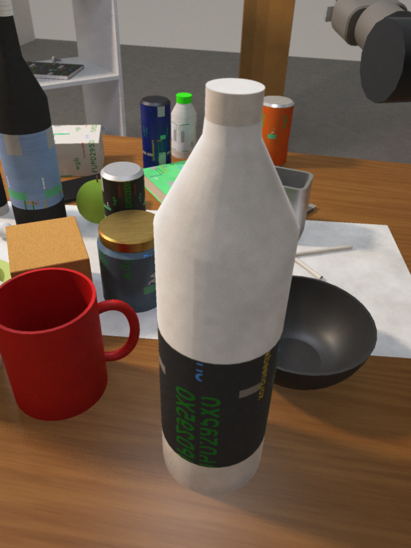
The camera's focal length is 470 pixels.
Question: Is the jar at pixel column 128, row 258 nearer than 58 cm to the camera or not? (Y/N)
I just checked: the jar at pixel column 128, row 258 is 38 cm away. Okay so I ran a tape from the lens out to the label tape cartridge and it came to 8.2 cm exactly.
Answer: Y

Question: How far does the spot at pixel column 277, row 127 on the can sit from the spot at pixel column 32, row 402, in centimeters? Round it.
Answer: about 49 cm

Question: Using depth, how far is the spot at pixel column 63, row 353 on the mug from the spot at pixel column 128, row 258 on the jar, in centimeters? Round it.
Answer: about 11 cm

